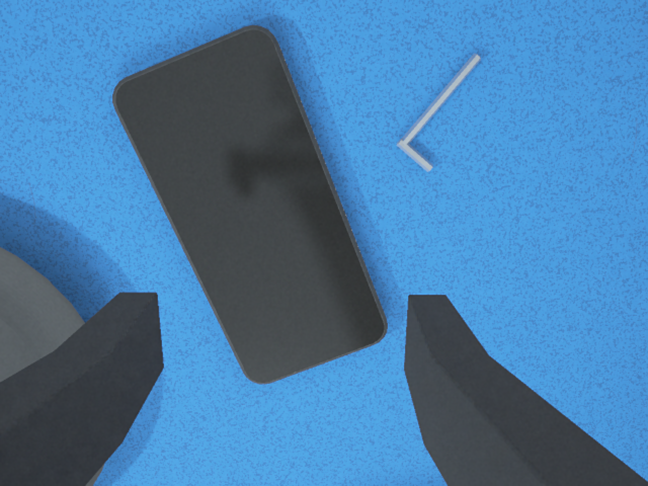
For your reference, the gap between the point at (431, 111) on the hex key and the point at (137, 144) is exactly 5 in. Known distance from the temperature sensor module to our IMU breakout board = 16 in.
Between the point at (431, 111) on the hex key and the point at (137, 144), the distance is 5 in.
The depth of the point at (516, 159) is 10 in.
